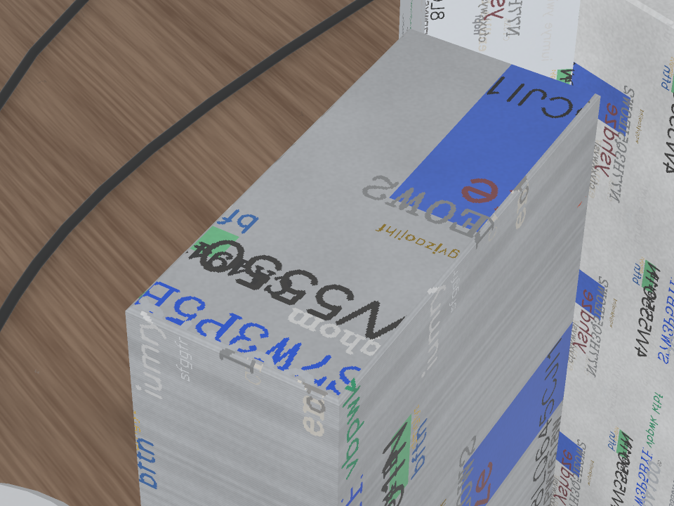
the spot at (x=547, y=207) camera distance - 35 cm
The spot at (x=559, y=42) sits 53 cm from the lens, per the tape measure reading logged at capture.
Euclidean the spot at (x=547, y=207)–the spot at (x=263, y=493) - 8 cm
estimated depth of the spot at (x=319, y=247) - 33 cm
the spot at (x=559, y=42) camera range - 53 cm
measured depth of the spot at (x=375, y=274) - 32 cm
